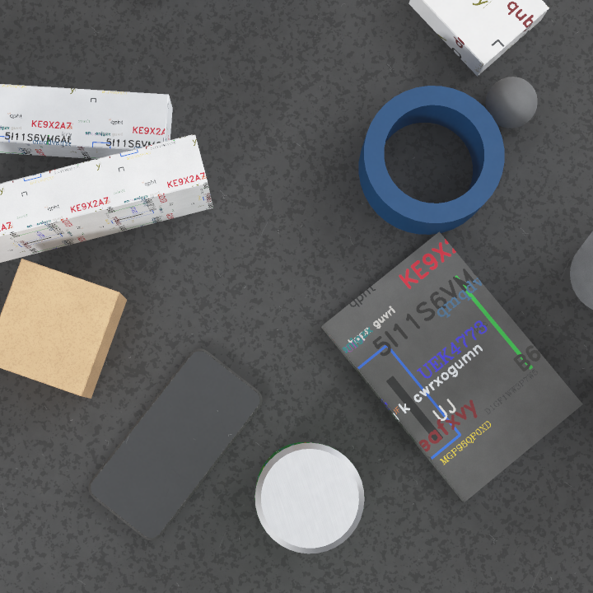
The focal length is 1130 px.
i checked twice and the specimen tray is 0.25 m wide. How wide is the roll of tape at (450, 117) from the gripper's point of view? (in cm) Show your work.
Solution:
Depth ≈ 86.9 cm
Opposite edges: (376, 212), (483, 106)
Apparent size = sqrt((483 - 376)^2 + (212 - 106)^2) = 151 px
Physical size = depth * apparent size / focal length = 86.9 * 151 / 1130 = 11.6 cm
